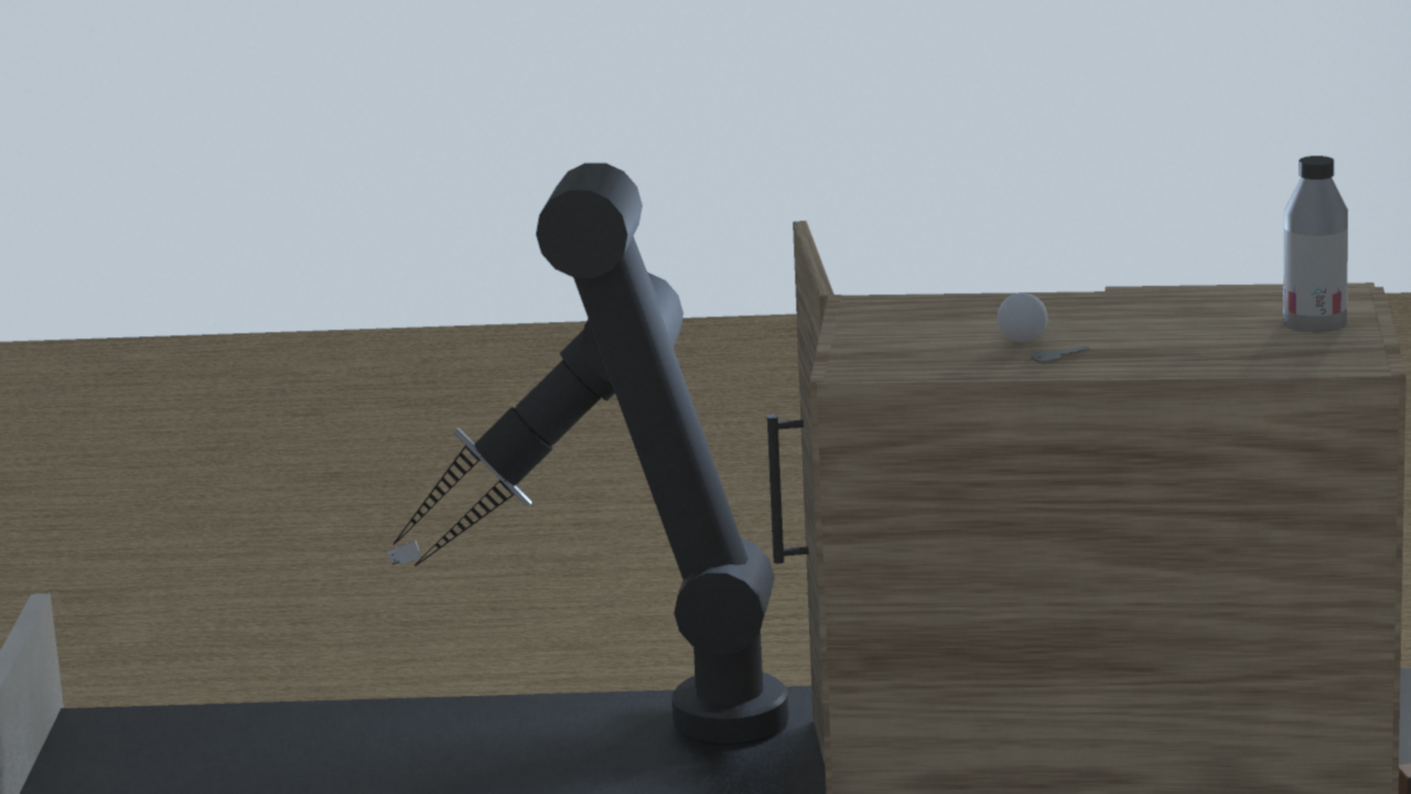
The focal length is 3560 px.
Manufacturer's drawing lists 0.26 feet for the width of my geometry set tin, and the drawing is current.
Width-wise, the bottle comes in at 0.2 feet.
